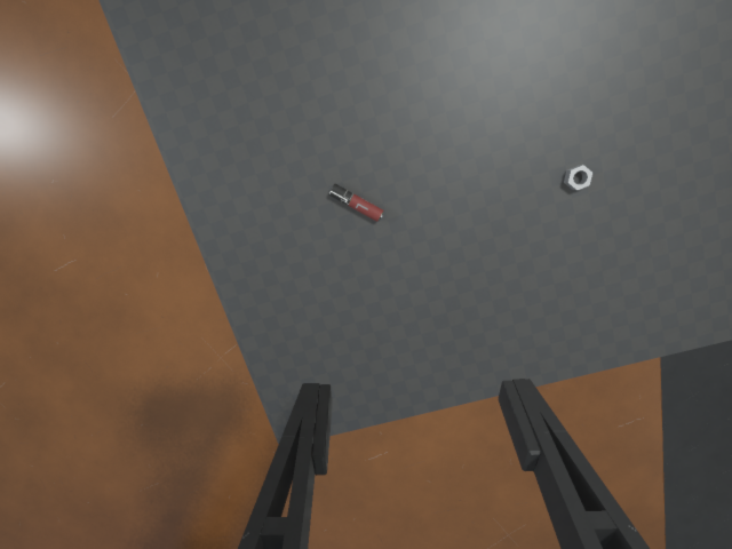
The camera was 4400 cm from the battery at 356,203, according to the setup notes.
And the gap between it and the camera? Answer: 4400 cm can't be right. It looks like about 31.3 cm.
